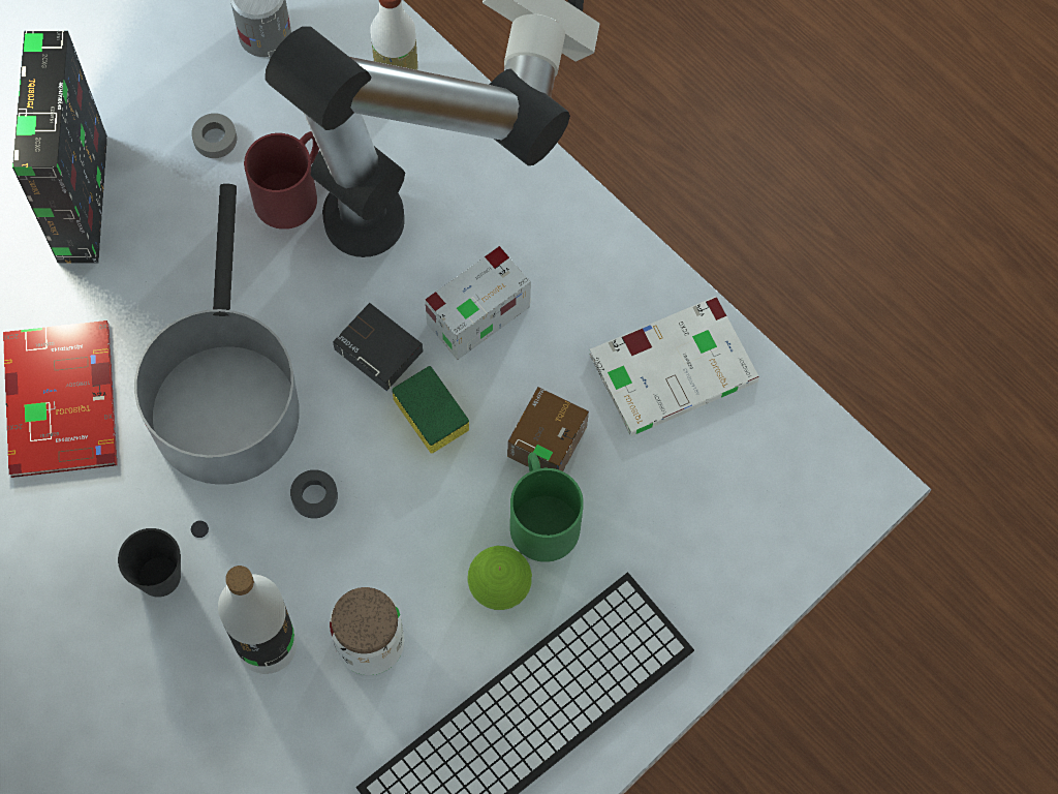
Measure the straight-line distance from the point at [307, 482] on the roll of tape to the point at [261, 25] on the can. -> 0.64 meters.
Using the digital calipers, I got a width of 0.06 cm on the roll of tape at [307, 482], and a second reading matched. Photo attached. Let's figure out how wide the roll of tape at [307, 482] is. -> Roughly 0.06 meters. The 0.06 cm figure must have the wrong number or unit.
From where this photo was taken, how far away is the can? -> 2.83 meters.
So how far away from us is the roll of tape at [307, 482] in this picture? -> 2.67 meters.
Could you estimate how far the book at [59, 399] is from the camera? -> 2.71 meters.
